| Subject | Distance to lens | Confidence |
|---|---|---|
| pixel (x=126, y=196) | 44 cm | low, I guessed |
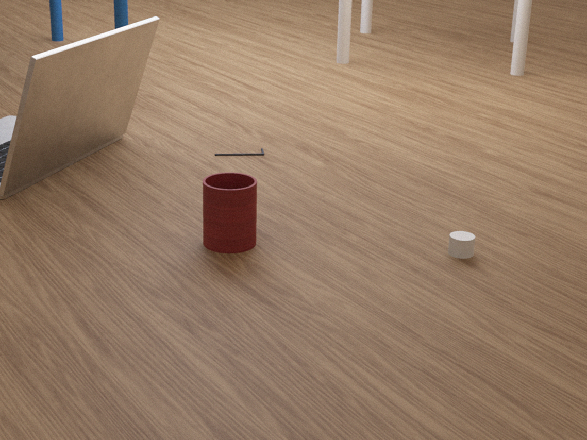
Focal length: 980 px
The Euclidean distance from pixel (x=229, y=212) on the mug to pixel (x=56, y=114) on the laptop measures 34.3 cm.
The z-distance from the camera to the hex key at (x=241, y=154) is 152 cm.
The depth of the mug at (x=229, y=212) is 114.4 cm.
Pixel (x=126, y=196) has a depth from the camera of 133.7 cm.
